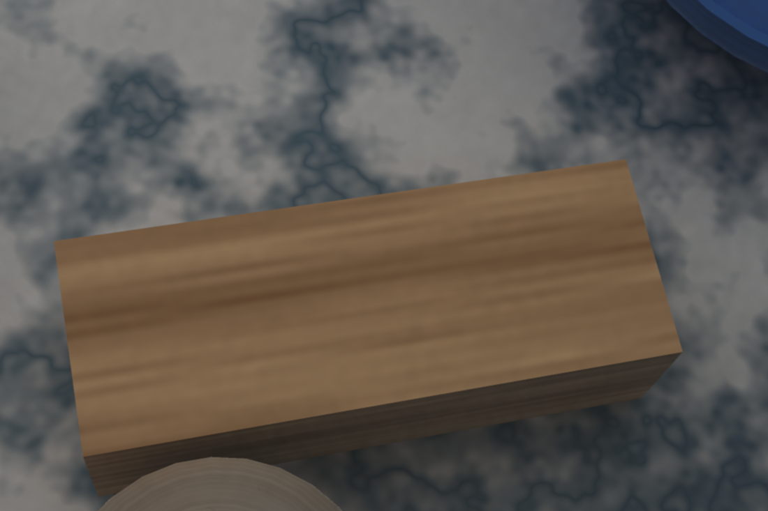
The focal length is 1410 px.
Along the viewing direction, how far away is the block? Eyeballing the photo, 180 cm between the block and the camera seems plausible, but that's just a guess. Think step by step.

Real size ≈ 13.3 cm
Opposite edges: (71, 369), (662, 284)
Apparent size = √((662 - 71)² + (369 - 284)²) = 597 px
Depth = focal length · real size / apparent size = 1410 · 13.3 / 597 = 31.4 cm
